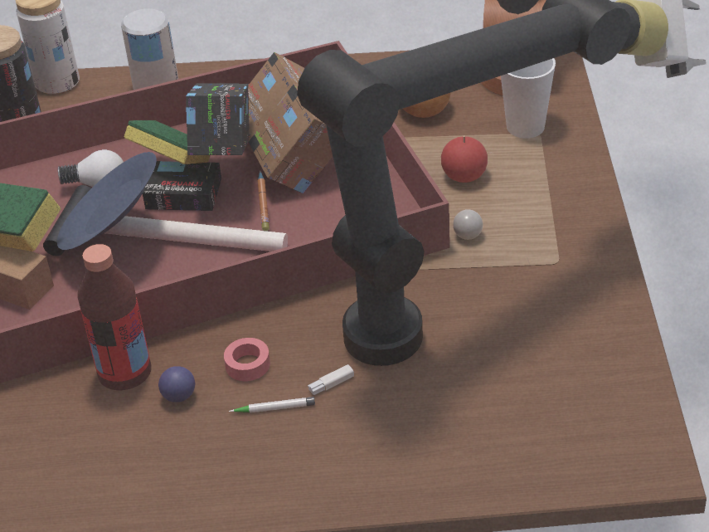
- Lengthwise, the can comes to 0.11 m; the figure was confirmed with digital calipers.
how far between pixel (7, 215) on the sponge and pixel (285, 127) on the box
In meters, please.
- Measured in 3D, the distance from pixel (7, 215) on the sponge to pixel (285, 127) on the box is 0.38 m.
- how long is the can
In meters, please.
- The true length of the can, not its pixel size, is 0.11 m.
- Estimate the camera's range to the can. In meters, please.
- The depth at the can is 2.04 m.
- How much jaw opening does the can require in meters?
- The width across the can works out to 0.07 m.
